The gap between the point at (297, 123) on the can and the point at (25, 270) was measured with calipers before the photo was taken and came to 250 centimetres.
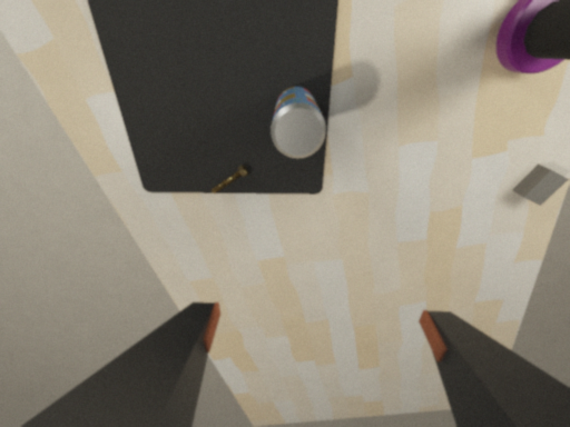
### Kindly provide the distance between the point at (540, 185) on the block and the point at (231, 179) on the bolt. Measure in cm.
64.3 centimetres

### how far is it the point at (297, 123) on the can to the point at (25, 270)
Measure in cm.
250 centimetres

